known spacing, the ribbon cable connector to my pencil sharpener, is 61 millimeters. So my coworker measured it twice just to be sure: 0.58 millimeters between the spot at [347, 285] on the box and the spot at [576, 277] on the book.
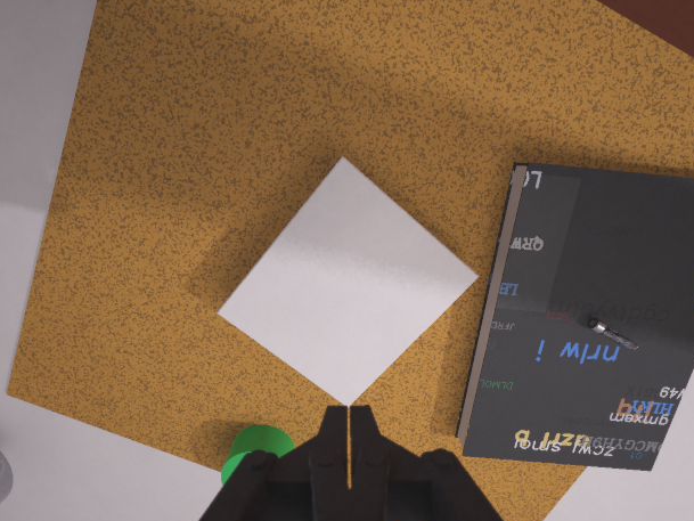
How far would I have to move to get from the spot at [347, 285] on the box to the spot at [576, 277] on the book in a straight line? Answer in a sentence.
That 0.58 millimeters doesn't fit this picture. I'd estimate 134 millimeters.
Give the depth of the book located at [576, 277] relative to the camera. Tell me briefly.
208 millimeters.
